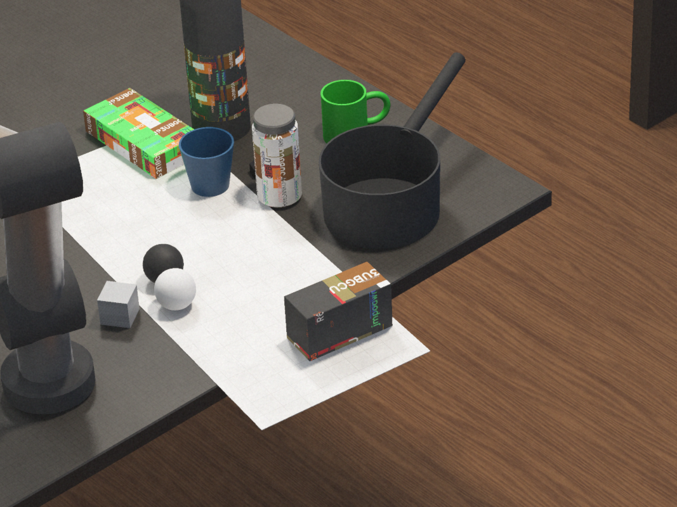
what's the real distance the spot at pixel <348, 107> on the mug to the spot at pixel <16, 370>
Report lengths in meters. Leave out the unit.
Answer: 0.68
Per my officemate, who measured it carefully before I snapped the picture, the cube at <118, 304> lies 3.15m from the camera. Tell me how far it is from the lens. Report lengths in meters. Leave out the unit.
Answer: 3.15
